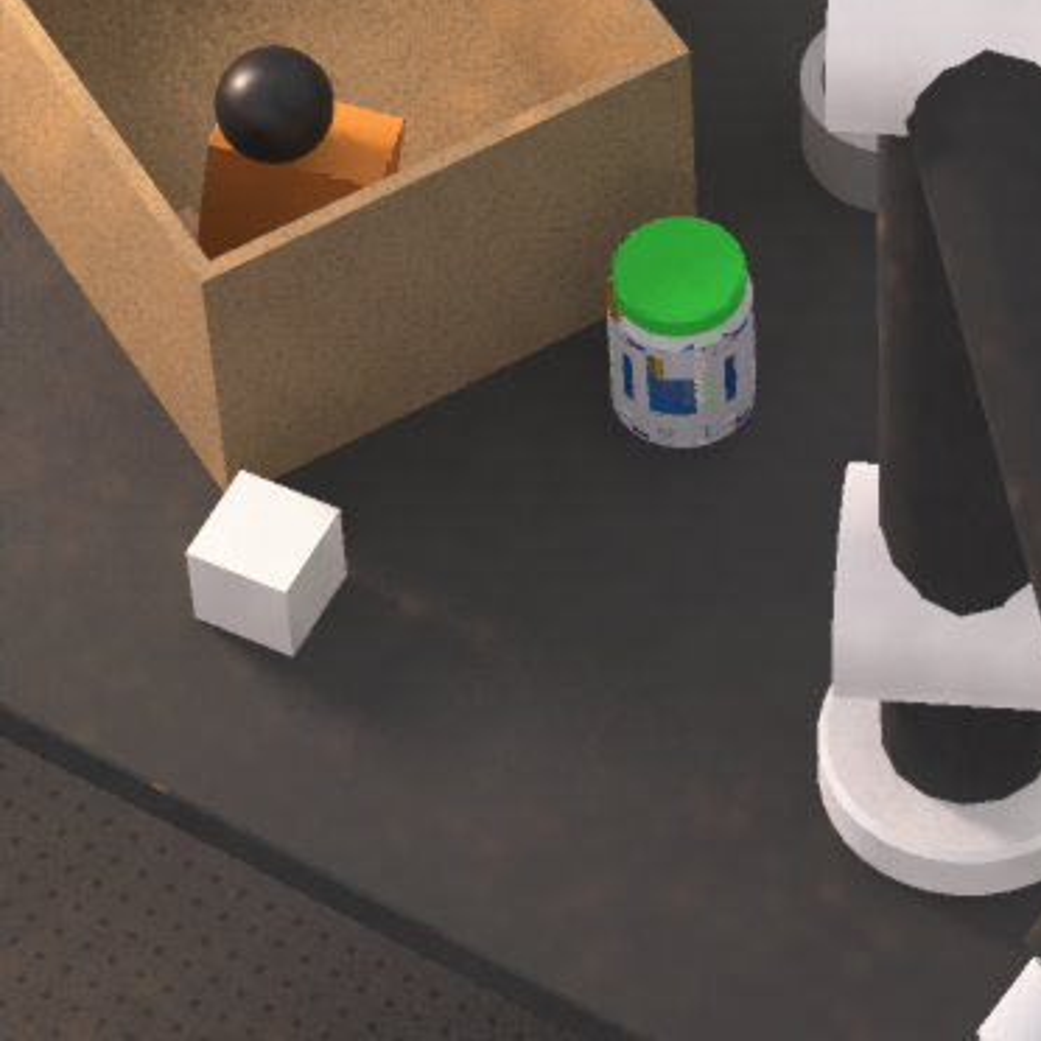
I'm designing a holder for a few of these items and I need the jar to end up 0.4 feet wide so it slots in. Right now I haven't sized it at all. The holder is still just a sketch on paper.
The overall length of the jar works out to 0.4 feet.
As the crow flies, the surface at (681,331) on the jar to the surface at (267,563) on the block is 0.7 feet.
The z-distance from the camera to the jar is 11.2 feet.
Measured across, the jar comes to 0.2 feet.
